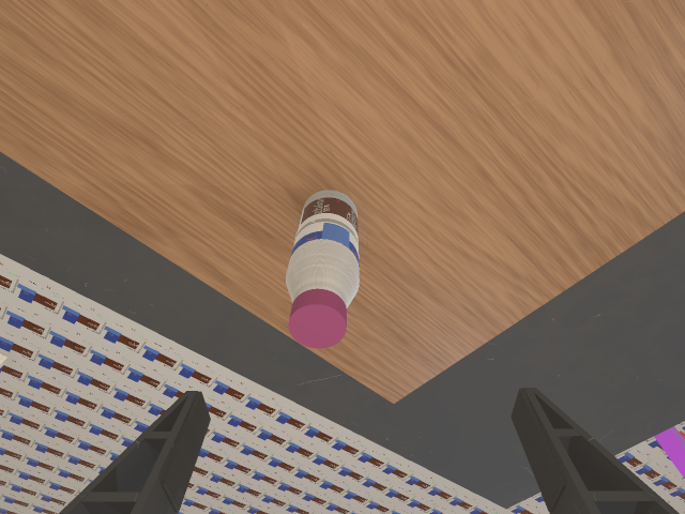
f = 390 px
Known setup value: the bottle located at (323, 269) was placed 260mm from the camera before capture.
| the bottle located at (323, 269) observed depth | 260mm |
